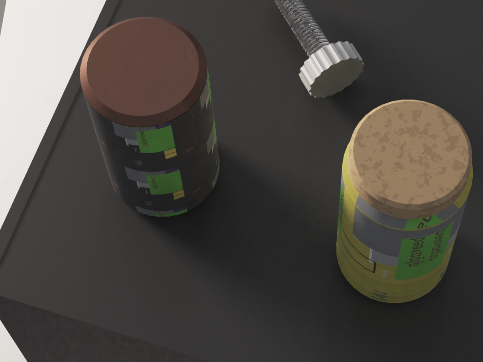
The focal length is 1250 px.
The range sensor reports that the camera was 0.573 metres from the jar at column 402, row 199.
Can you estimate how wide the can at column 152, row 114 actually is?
0.06 metres.
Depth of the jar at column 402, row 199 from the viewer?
0.573 metres.
